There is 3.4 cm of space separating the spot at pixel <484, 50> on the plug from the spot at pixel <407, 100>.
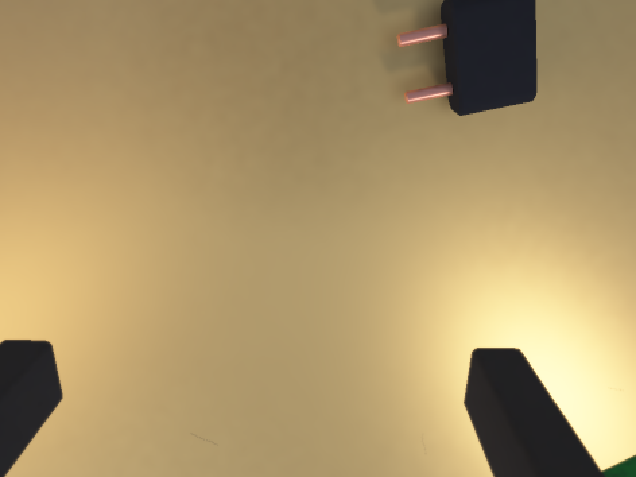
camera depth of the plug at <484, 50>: 18.2 cm
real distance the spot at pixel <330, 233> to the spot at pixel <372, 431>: 13.5 cm
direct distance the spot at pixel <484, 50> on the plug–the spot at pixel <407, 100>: 3.4 cm
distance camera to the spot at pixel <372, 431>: 29.3 cm
